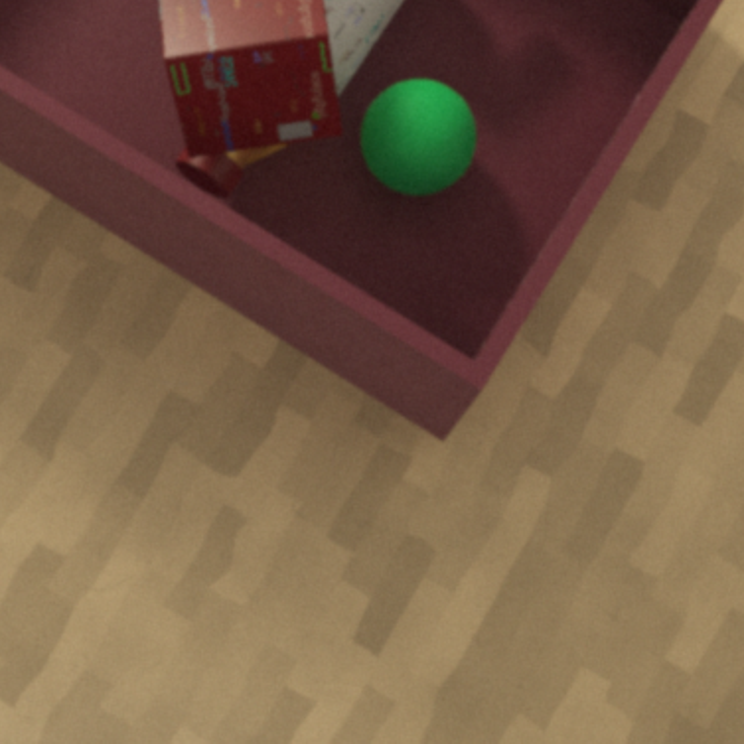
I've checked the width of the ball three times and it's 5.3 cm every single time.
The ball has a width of 5.3 cm.
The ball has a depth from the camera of 81.8 cm.
